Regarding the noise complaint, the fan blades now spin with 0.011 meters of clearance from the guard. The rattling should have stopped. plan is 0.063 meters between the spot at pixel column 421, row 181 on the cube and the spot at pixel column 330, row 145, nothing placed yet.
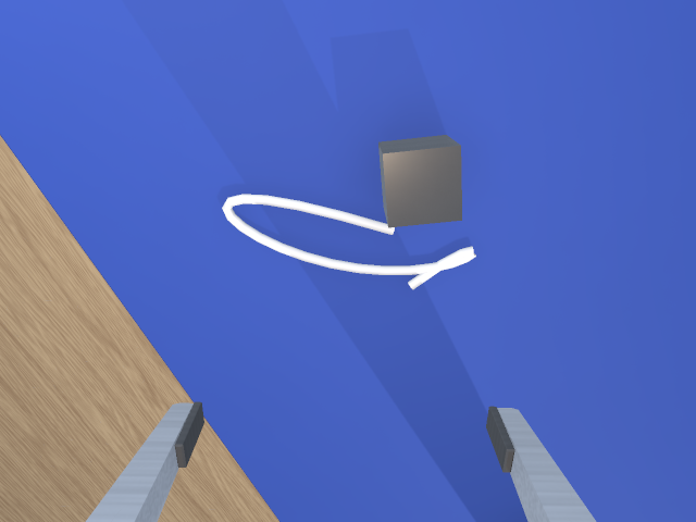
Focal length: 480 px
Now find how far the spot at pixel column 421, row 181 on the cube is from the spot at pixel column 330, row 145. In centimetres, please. 7.1
